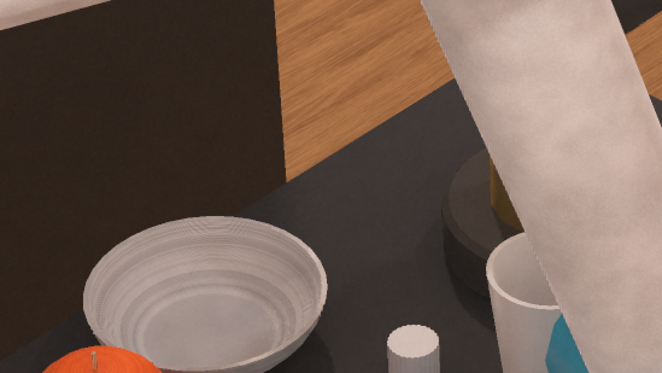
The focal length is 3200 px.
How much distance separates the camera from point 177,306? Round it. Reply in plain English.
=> I'd say 1.8 m.
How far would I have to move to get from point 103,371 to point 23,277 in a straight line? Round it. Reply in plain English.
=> They're about 0.5 m apart.
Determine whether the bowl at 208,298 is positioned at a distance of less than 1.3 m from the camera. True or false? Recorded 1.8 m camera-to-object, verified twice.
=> false
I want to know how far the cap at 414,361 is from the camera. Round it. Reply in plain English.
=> That's 1.7 m.
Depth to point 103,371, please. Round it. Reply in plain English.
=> 1.6 m.
